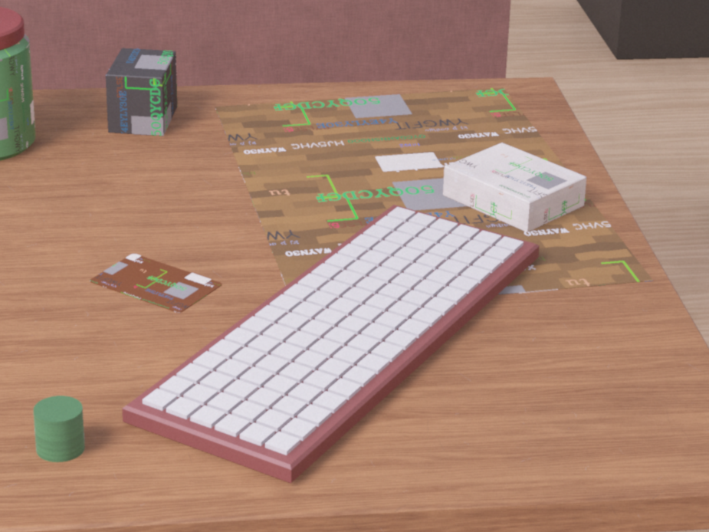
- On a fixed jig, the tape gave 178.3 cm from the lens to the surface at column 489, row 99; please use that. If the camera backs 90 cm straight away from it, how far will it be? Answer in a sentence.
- That comes to 268.3 cm.
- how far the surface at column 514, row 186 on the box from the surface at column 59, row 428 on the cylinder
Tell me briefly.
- Straight line: 51.3 cm.
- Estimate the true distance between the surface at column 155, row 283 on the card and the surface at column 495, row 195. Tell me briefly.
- Straight line: 31 cm.
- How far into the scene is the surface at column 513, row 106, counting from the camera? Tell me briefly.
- Depth: 176.7 cm.
